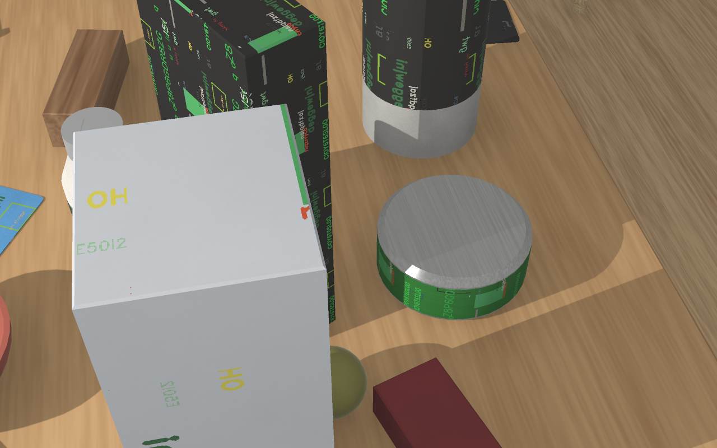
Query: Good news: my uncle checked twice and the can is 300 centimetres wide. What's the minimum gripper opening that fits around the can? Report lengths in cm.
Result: Roughly 8.2 centimetres. The 300 centimetres figure must have the wrong number or unit.
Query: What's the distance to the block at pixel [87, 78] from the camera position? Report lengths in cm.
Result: Roughly 60.1 centimetres.
